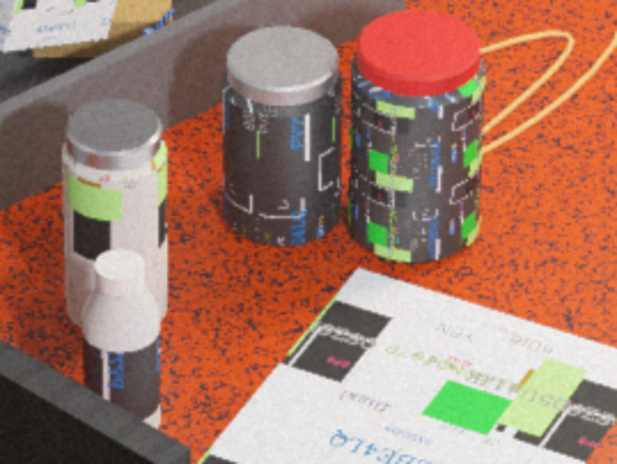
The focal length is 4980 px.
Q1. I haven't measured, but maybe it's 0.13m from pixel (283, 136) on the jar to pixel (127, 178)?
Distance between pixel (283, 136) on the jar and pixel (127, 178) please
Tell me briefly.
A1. About 0.14m, straight-line.

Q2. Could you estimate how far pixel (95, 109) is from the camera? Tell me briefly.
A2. 3.1m from the camera.

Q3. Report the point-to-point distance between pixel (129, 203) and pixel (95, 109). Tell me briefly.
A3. approx 0.06m

